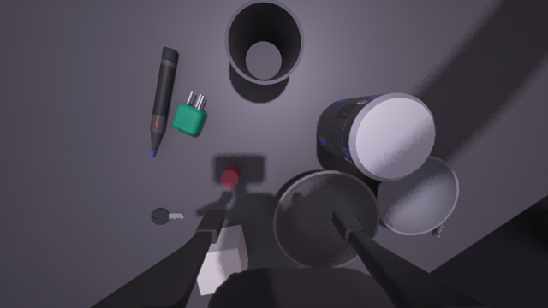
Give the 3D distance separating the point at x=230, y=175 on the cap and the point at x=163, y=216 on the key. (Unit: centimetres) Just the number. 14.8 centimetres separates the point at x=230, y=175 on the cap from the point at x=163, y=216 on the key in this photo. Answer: 14.8
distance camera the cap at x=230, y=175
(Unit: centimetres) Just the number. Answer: 32.9
